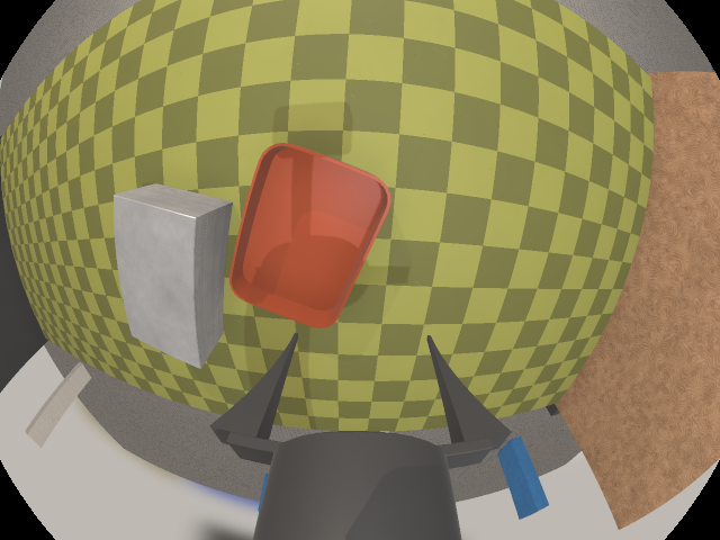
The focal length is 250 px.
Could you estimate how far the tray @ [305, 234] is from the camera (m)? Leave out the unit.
0.253
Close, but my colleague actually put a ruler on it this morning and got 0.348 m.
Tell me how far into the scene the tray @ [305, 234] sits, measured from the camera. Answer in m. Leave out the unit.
0.348
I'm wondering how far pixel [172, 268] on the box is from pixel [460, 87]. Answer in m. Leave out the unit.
0.452
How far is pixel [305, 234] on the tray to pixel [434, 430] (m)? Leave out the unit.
2.478
